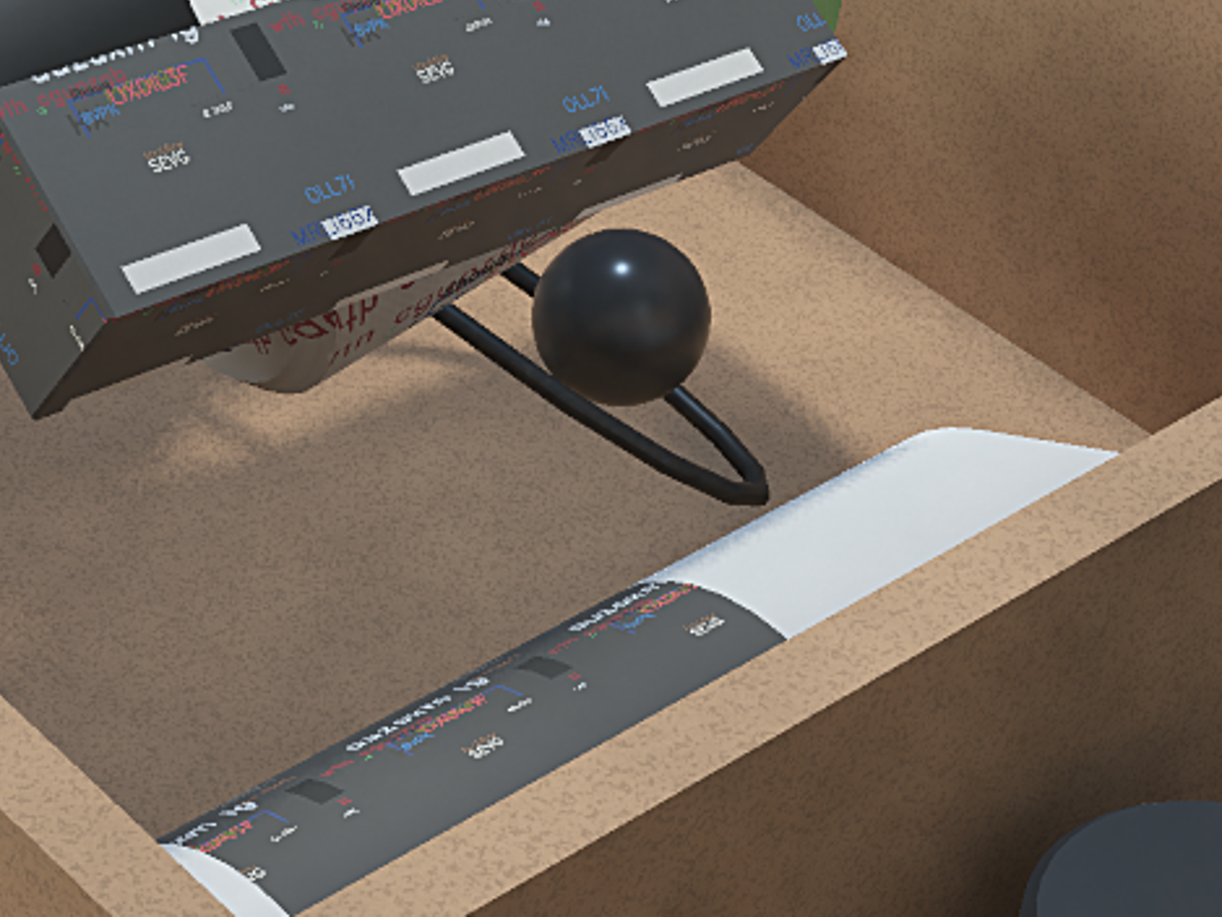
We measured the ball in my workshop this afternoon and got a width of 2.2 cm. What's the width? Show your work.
Physical size ~ 2.2 cm (given)
There's nothing to calculate: the width is 2.2 cm.
